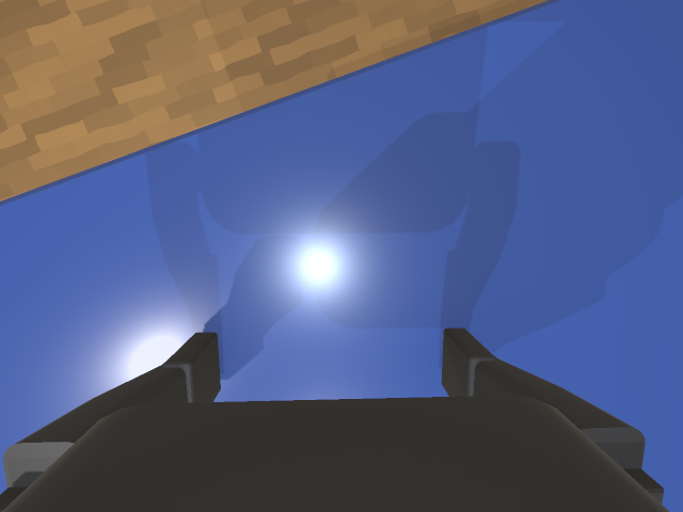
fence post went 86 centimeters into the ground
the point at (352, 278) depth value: 12.9 centimeters
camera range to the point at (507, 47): 11.9 centimeters
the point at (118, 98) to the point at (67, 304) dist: 95 centimeters
